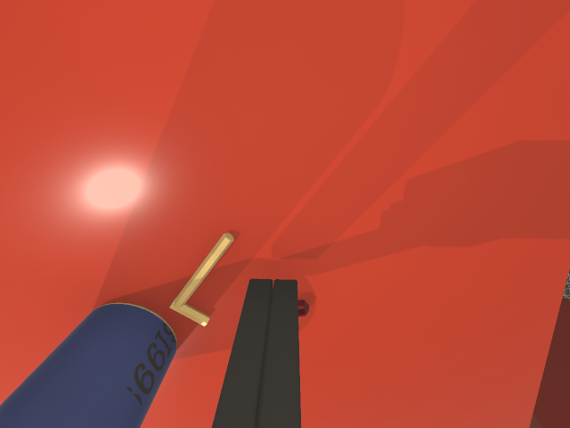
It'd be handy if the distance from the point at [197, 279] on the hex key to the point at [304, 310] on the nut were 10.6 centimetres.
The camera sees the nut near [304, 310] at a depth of 16.8 centimetres.
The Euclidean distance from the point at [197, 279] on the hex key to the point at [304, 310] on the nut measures 7.3 centimetres.
